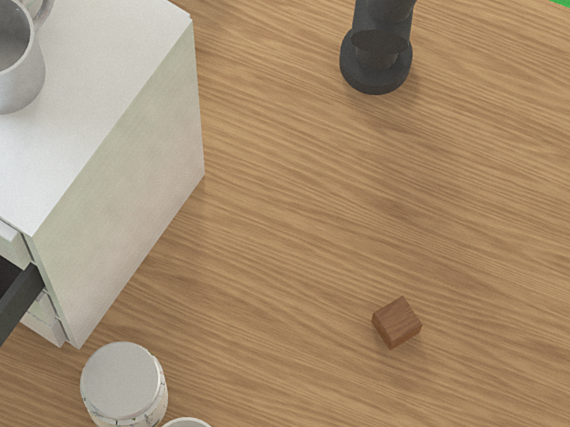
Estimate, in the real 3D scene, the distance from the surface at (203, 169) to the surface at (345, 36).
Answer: About 0.23 meters.
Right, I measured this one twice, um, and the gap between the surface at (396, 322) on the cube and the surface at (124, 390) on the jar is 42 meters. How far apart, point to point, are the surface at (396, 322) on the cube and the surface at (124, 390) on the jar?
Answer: I think there's been a mix-up: it looks like 0.31 meters, not 42 meters.
